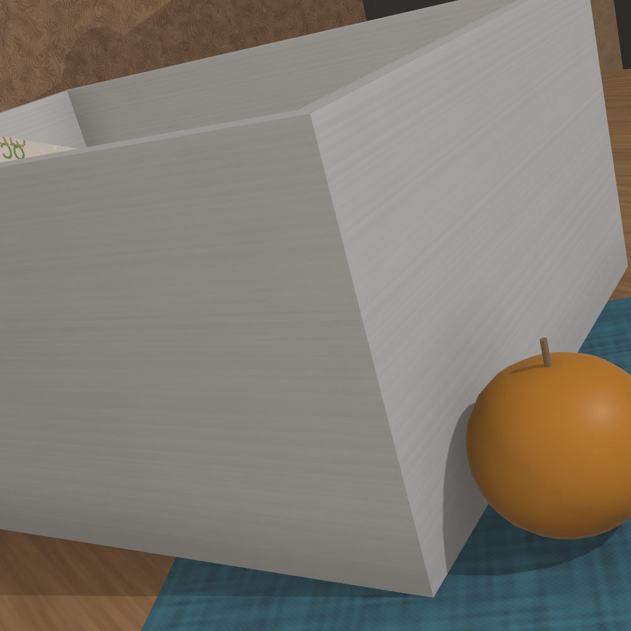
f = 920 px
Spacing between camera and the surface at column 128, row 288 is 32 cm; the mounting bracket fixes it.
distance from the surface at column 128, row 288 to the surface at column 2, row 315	7.3 cm
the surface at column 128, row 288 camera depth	32 cm
